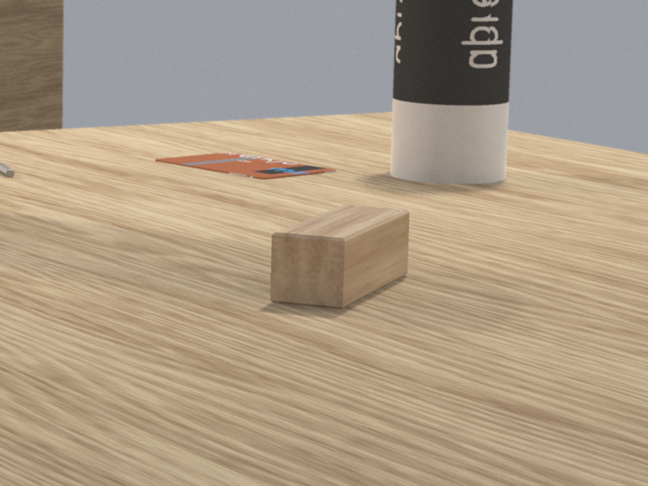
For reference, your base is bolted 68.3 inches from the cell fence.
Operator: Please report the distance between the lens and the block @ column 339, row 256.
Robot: approximately 32.4 inches
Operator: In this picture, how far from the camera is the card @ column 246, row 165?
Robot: approximately 47.2 inches
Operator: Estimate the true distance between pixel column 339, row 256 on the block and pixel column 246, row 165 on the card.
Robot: approximately 15 inches
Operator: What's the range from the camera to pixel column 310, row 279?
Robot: approximately 32.6 inches
